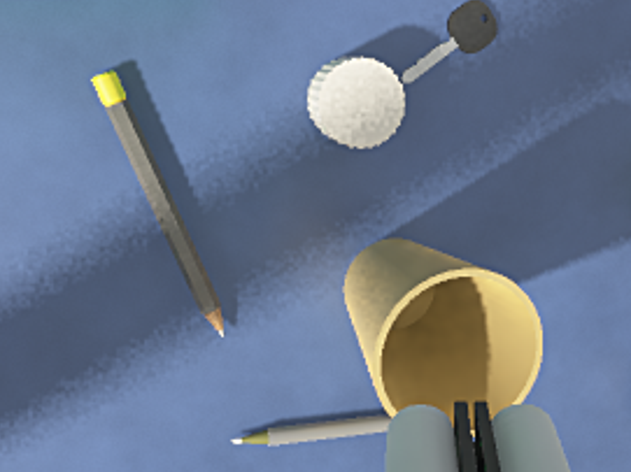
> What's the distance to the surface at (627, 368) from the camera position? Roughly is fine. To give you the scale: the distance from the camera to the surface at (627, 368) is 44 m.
I think there's been a mix-up: it looks like 44 cm, not 44 m.
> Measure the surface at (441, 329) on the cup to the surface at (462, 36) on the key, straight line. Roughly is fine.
14 cm.
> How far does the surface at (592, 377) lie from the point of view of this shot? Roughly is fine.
43 cm.
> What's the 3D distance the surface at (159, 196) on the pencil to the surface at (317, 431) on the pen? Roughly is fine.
14 cm.
